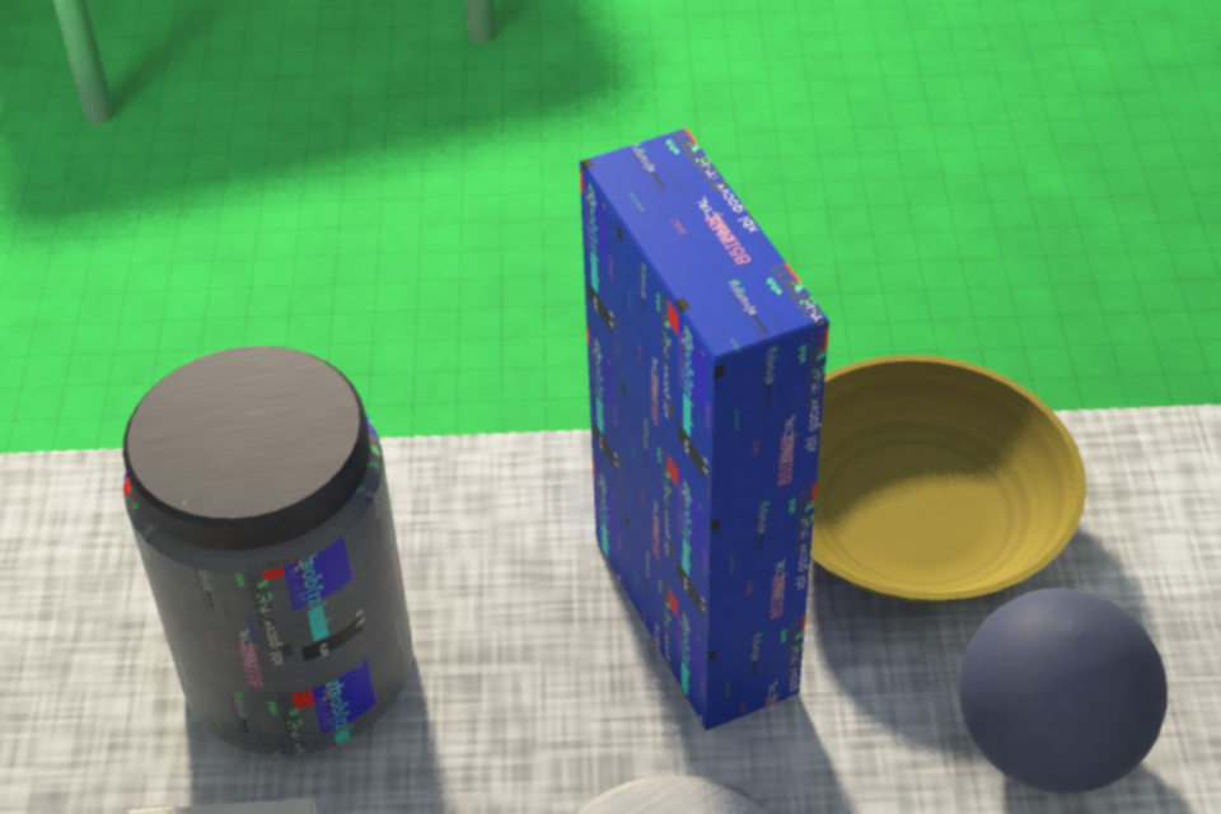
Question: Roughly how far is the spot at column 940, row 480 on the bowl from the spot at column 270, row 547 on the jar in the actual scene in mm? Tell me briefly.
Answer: About 273 mm, straight-line.

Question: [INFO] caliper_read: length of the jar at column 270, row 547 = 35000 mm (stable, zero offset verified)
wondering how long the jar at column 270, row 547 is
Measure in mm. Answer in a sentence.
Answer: I think there's been a mix-up: it looks like 141 mm, not 35000 mm.

